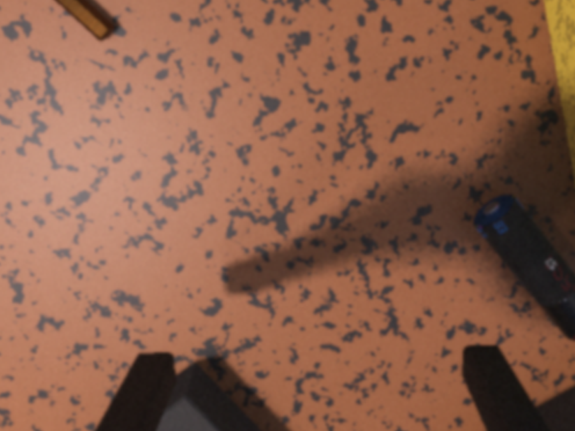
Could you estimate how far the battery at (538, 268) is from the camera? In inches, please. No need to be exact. Seen from the camera, the battery at (538, 268) lies at a depth of 6 inches.
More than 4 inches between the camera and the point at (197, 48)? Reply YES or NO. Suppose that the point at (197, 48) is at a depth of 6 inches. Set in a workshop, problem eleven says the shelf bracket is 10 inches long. YES
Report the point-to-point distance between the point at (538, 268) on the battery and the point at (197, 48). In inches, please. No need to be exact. The 3D distance between the point at (538, 268) on the battery and the point at (197, 48) comes to 5 inches.
